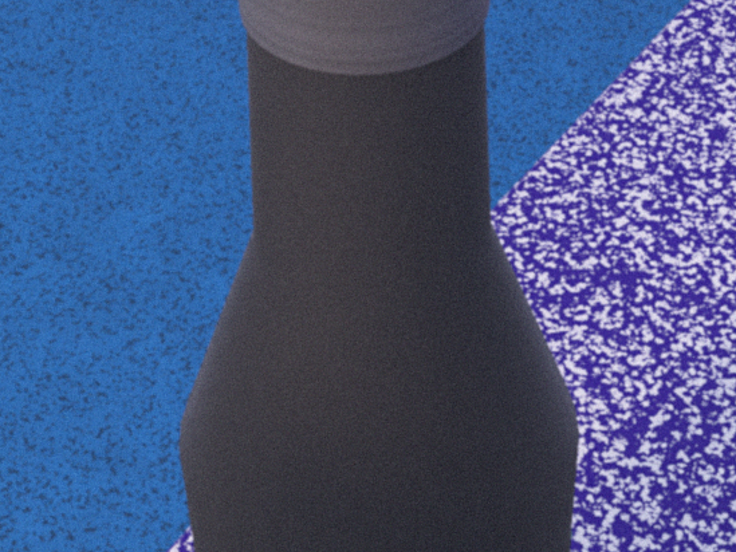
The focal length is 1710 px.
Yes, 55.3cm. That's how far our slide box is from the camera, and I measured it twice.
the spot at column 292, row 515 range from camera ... 23.3cm
